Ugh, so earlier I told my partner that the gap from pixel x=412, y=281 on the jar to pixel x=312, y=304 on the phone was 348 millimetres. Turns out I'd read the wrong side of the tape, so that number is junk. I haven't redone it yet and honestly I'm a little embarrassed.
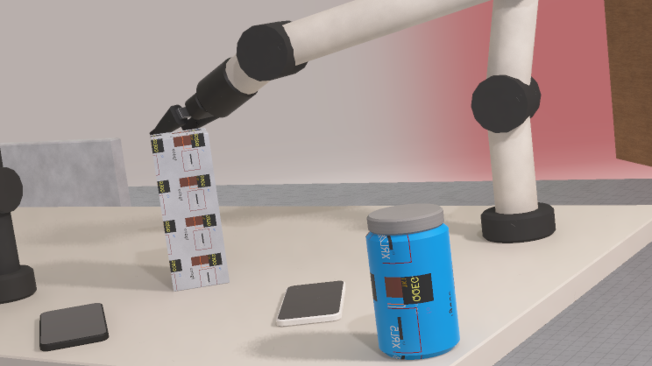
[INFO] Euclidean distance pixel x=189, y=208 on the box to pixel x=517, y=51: 454 millimetres
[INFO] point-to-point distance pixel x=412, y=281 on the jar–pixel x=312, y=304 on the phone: 249 millimetres
